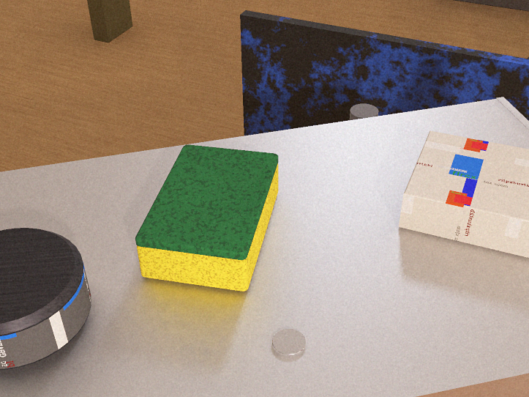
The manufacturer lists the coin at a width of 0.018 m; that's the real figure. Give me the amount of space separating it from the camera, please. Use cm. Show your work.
Physical size = 1.8 cm (as stated)
Opposite edges: (272, 342), (305, 342)
Size in the image = 305 - 272 = 33 px
Focal length ≈ 690 px
Distance = focal length × physical size / size in the image = 690 × 1.8 / 33 = 37.6 cm
